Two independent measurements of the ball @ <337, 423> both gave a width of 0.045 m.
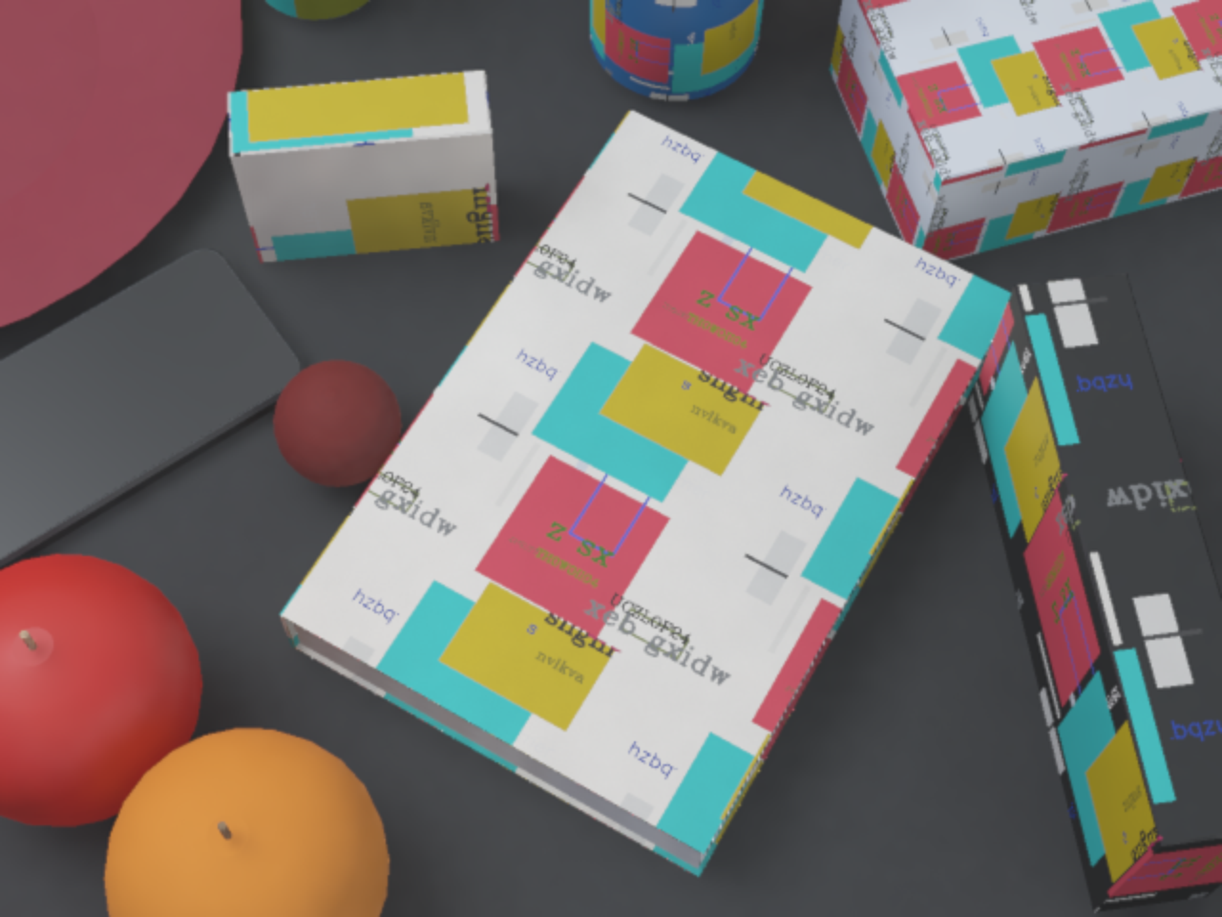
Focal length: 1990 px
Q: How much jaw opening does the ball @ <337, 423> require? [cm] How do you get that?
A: Physical size = 4.5 cm (as stated)
There's nothing to calculate: the width is 4.5 cm.
